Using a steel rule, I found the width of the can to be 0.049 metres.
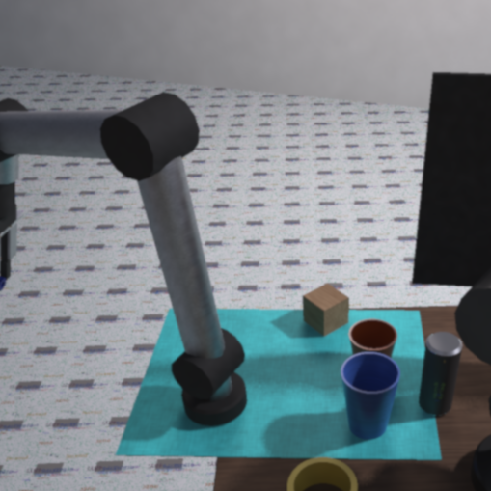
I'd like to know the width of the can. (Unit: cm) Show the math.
Actual span ~ 4.9 cm (as stated)
No estimate is needed, so the answer is 4.9 cm.
